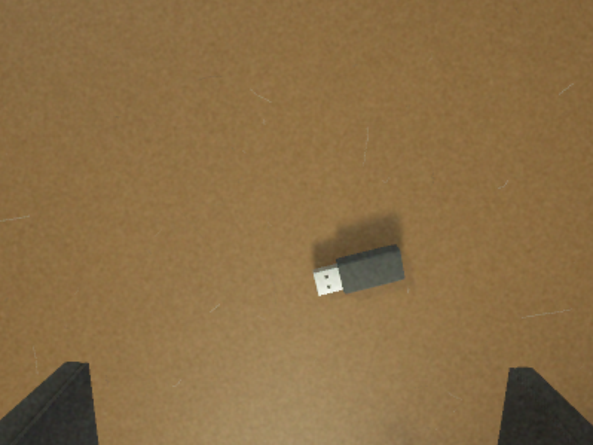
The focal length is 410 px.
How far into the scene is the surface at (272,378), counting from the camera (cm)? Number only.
21.5

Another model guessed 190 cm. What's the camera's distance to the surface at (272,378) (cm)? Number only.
21.5

